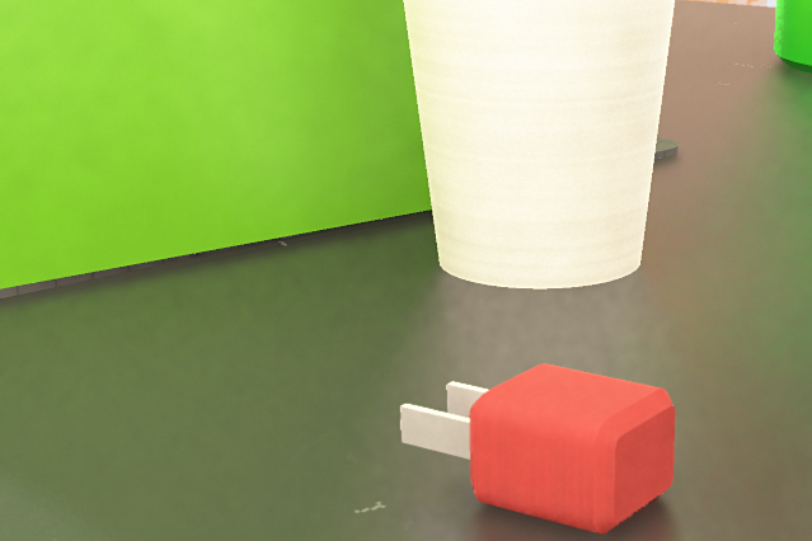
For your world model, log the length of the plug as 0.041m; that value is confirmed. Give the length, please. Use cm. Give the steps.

Real span ≈ 4.1 cm (your figure)
Answer: 4.1 cm
